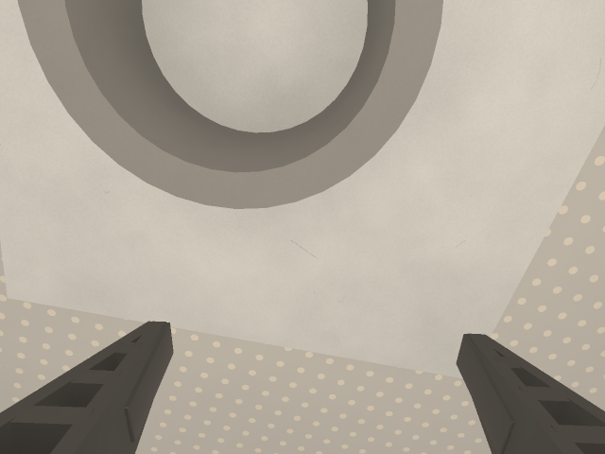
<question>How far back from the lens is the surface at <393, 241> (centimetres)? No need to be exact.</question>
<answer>17 centimeters</answer>
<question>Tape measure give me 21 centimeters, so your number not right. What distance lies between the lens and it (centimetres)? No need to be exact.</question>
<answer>21 centimeters</answer>
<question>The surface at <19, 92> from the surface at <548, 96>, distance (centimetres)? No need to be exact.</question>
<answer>23 centimeters</answer>
